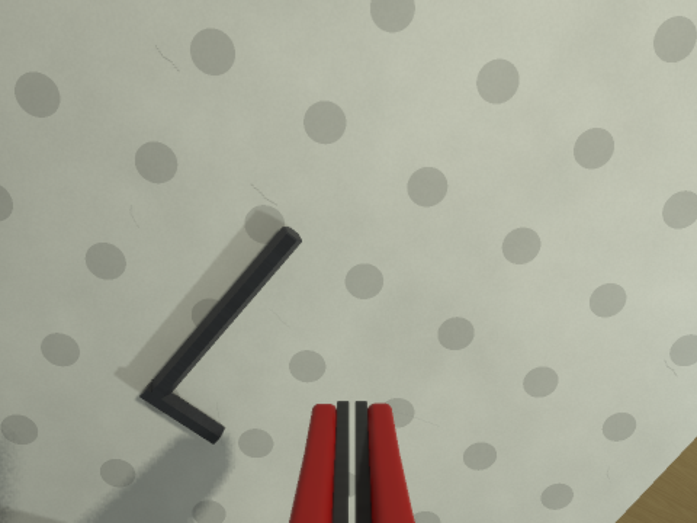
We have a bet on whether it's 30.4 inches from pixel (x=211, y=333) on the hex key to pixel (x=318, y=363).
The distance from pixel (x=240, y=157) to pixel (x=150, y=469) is 4.6 inches.
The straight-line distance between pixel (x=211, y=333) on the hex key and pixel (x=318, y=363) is 1.4 inches.
